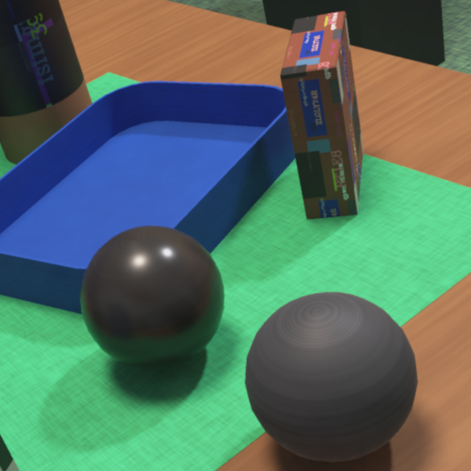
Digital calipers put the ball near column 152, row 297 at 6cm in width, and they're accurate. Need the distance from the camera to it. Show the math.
Actual size ≈ 6.0 cm, as given
Opposite edges: (80, 297), (224, 297)
Apparent size = 224 - 80 = 144 px
Focal length ≈ 870 px
Depth = focal length × actual size / apparent size = 870 × 6.0 / 144 = 36.2 cm
